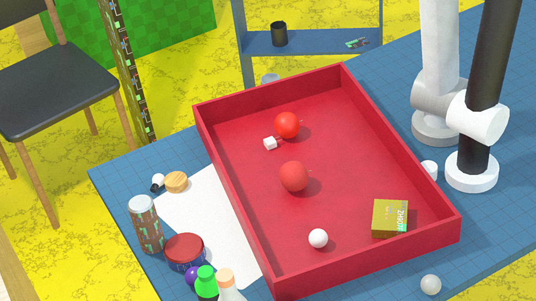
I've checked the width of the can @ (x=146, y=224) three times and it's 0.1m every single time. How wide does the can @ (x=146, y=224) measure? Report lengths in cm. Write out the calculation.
True size = 10.0 cm, as given
So the width is 10.0 cm.
